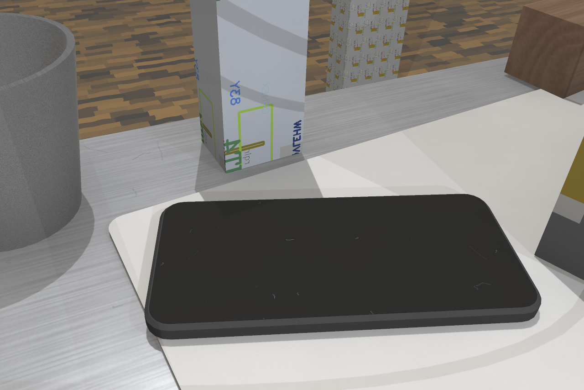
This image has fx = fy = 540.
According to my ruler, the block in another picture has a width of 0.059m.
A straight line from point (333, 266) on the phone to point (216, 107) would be 0.106m long.
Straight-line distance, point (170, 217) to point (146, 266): 0.026m.
